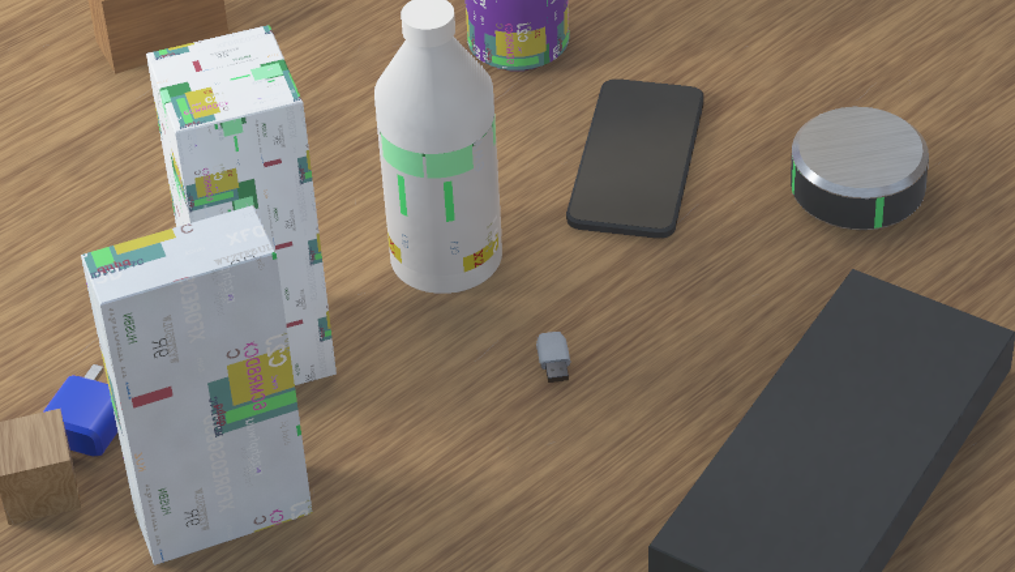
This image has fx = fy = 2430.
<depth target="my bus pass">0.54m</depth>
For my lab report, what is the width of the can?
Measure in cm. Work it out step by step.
Distance ≈ 150.0 cm
Edge pixels: (791, 168), (926, 168)
Span in pixels = 926 − 791 = 135 px
Real span = distance × span in pixels ÷ focal length = 150.0 × 135 ÷ 2430 = 8.3 cm
